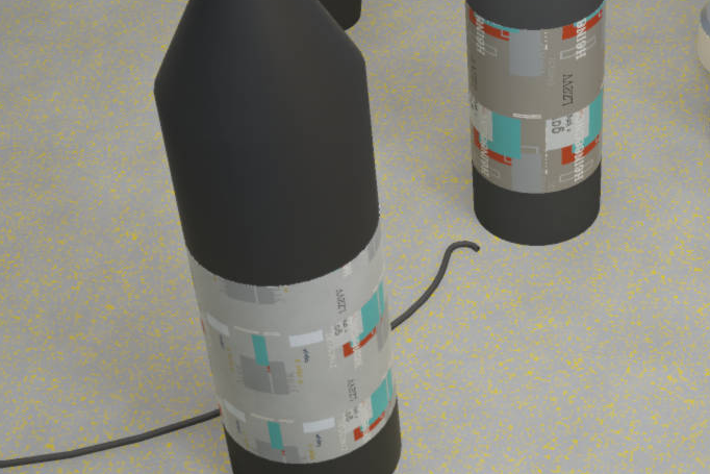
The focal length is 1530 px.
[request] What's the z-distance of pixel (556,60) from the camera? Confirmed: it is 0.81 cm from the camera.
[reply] 0.81 cm can't be right. It looks like about 0.805 meters.
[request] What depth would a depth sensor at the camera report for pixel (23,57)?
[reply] About 1.081 meters
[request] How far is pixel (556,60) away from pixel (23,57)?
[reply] About 0.437 meters
